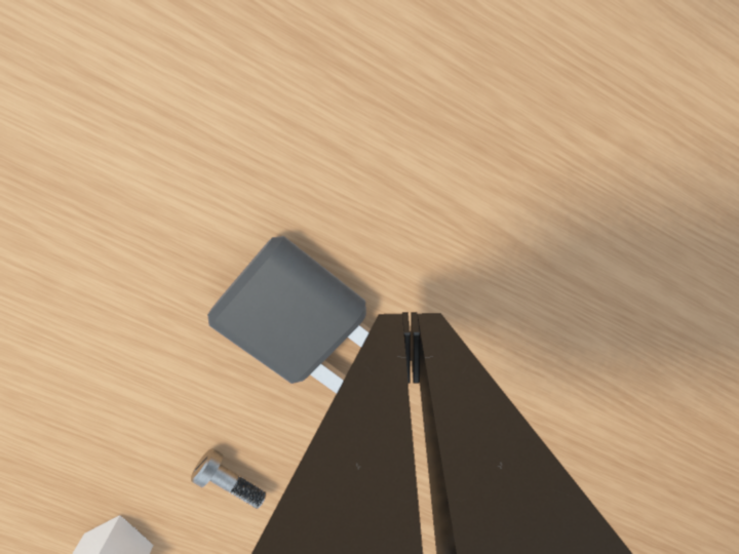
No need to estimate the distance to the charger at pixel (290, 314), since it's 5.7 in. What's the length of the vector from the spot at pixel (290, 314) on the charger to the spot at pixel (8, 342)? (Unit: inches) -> 3.7 in.
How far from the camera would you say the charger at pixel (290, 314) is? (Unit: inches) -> 5.7 in.
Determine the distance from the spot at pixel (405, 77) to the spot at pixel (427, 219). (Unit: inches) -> 1.5 in.
